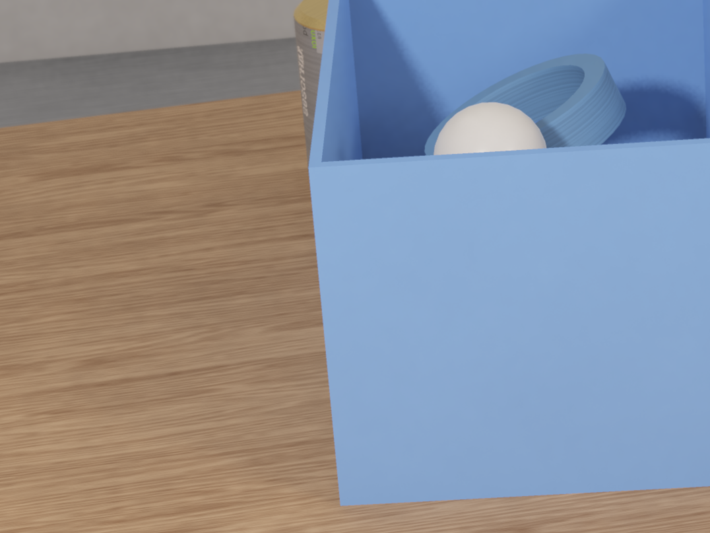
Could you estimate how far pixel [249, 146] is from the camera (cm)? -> 166.4
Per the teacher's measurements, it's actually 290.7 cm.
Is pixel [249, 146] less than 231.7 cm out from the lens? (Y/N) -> N
